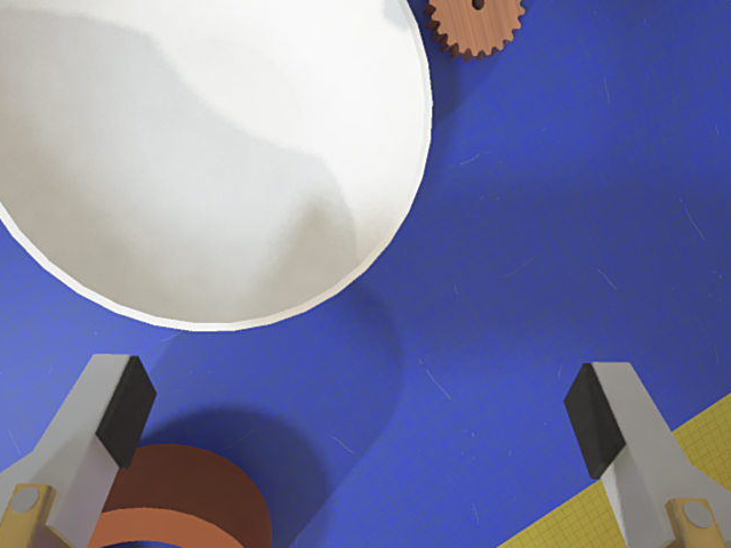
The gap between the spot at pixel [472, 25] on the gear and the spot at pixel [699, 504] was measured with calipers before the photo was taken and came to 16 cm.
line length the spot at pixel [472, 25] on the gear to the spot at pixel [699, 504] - 16 cm
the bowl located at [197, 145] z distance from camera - 16.6 cm
